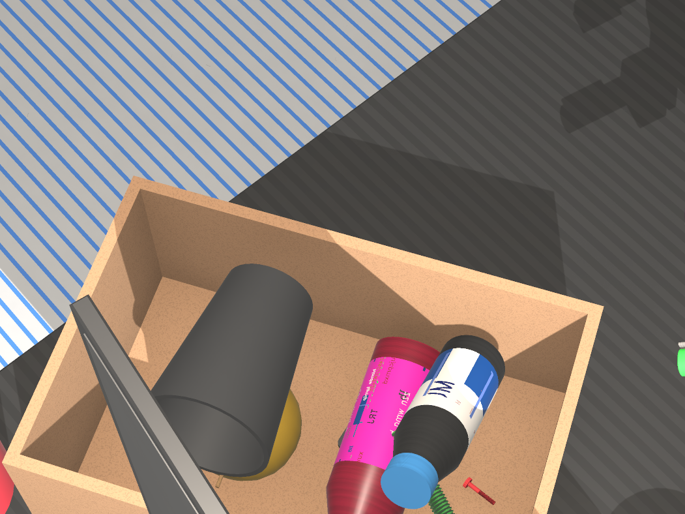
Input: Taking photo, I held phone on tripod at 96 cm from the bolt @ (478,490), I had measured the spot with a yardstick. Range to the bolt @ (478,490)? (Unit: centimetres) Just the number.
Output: 96
